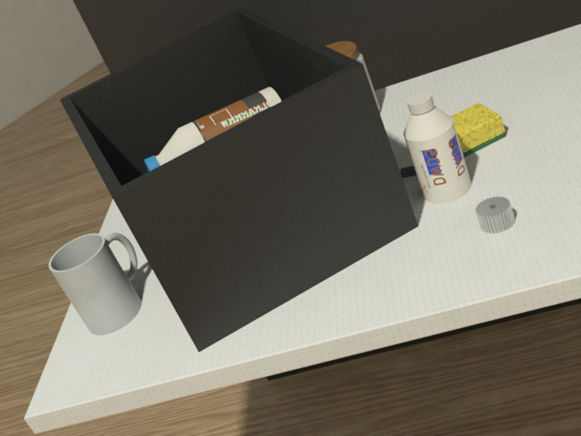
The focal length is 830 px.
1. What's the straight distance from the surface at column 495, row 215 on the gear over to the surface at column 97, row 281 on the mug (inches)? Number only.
18.8
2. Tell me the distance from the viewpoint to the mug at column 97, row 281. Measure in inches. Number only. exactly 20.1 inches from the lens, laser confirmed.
20.1
